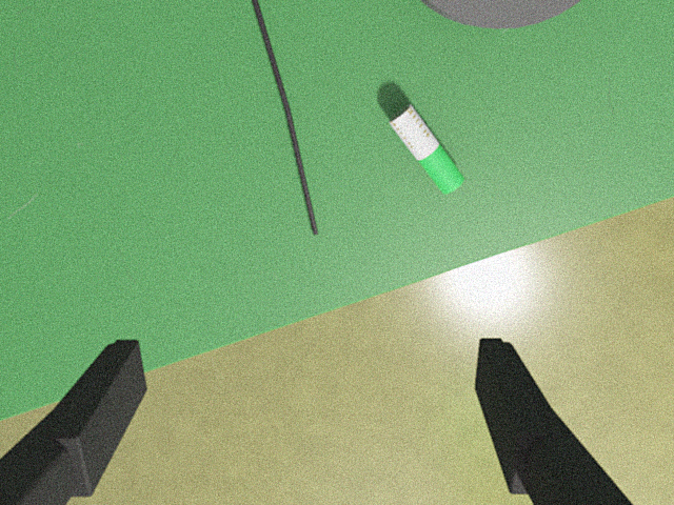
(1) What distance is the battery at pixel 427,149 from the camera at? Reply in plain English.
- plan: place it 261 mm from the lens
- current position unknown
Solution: The z-distance from the camera to the battery at pixel 427,149 is 292 mm.
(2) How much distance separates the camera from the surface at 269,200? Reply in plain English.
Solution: The camera depth at the surface at 269,200 is 317 mm.
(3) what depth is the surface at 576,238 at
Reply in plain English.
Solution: The camera is separated from the surface at 576,238 by 1105 mm.
